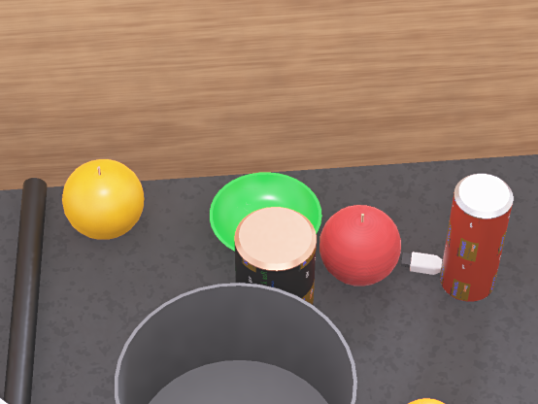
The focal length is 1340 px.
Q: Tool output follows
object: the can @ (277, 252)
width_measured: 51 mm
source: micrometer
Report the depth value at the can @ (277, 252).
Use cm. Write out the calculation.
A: Actual size = 5.1 cm (from the question)
Endpoints: (235, 253), (315, 257)
Size in pixels = √((315 − 235)² + (257 − 253)²) = 80 px
Depth = focal length × actual size / size in pixels = 1340 × 5.1 / 80 = 85.4 cm
